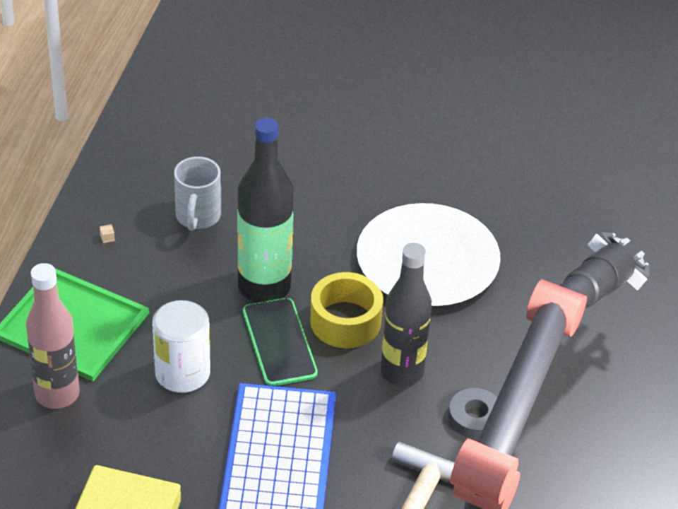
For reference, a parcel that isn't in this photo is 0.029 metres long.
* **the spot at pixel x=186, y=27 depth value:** 2.9 metres
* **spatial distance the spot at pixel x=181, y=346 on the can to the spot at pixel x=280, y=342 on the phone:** 0.2 metres
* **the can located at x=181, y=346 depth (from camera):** 2.3 metres
